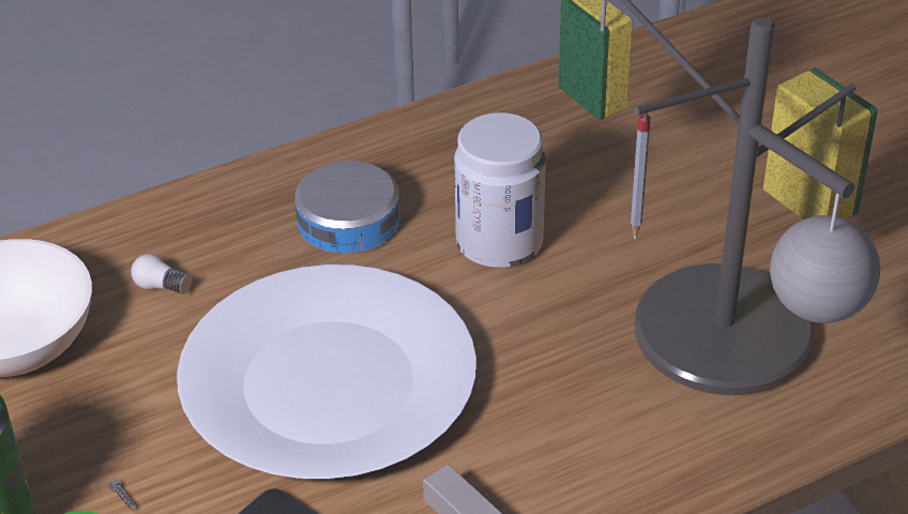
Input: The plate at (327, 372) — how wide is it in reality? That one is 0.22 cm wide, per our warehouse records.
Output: 0.22 cm can't be right. It looks like about 0.218 m.
